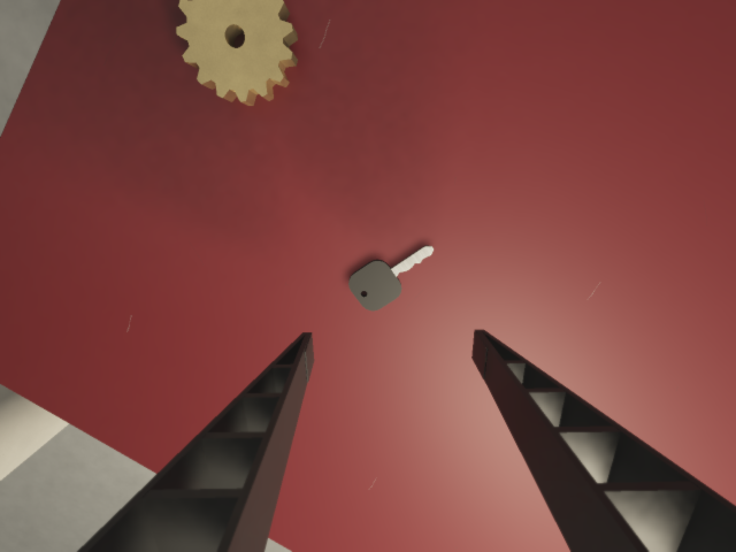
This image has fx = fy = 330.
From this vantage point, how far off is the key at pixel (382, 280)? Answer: I'd say 19.4 cm.
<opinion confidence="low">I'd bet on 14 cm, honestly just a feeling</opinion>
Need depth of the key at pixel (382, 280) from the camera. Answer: The depth is 19.4 cm.
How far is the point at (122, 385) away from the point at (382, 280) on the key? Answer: It's about 19.4 cm.
